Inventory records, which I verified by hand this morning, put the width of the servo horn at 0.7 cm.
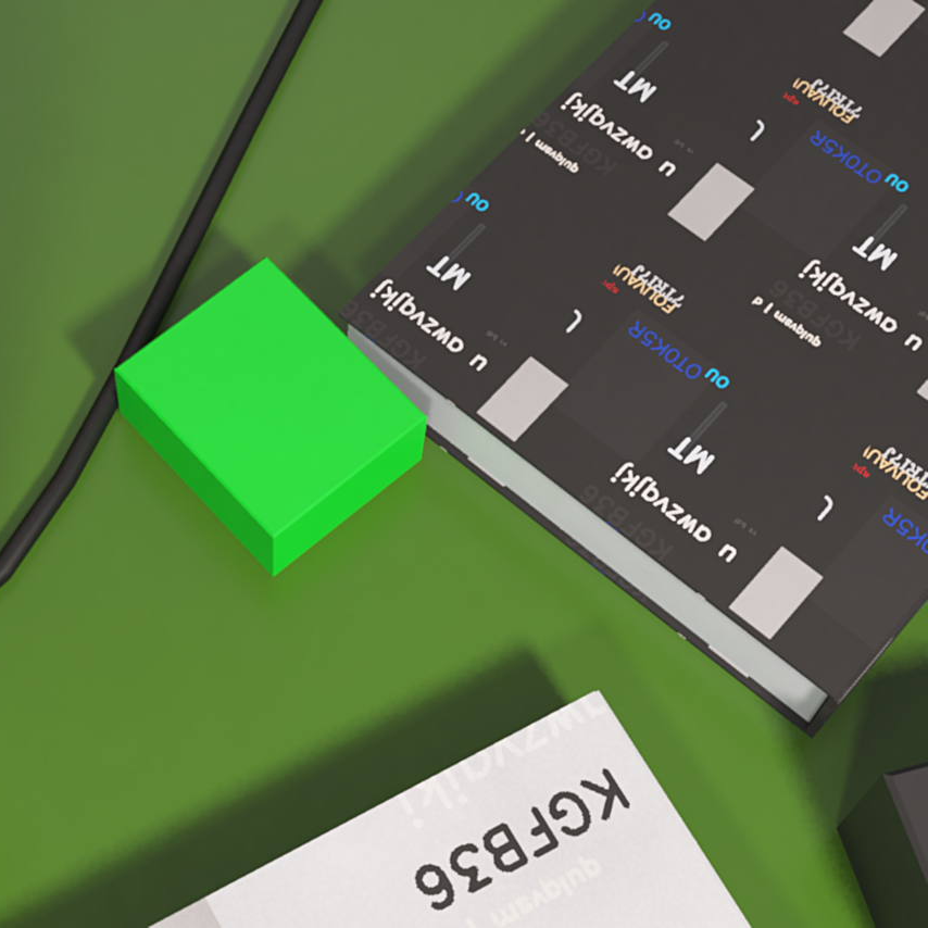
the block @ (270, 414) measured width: 5.4 cm
